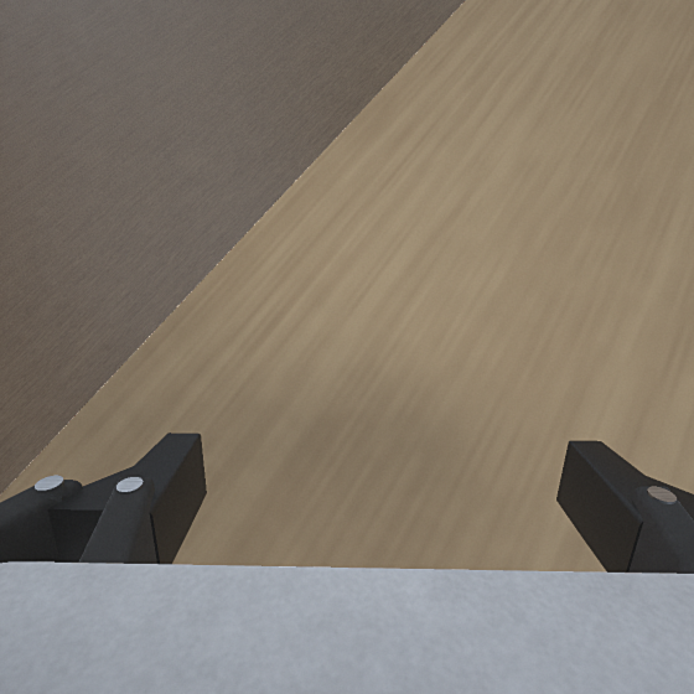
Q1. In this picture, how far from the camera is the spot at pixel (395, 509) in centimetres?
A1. 14.3

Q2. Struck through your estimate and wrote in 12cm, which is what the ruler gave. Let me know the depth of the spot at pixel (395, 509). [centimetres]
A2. 12

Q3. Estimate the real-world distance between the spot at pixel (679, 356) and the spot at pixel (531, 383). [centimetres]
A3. 4.7

